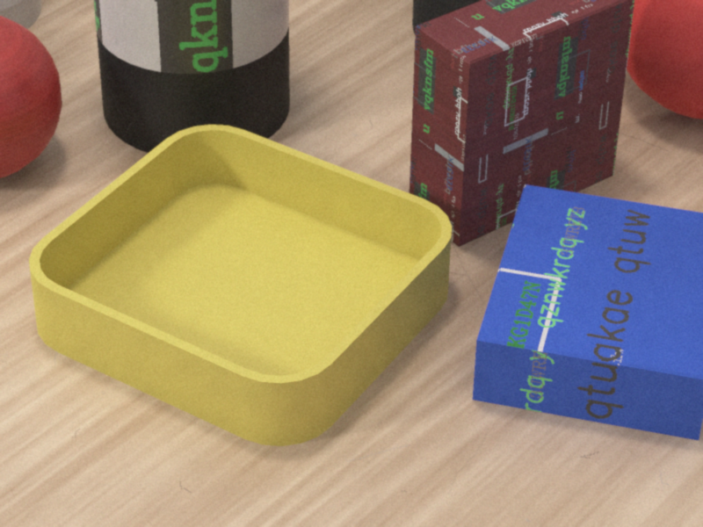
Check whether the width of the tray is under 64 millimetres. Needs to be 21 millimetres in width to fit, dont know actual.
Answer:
no
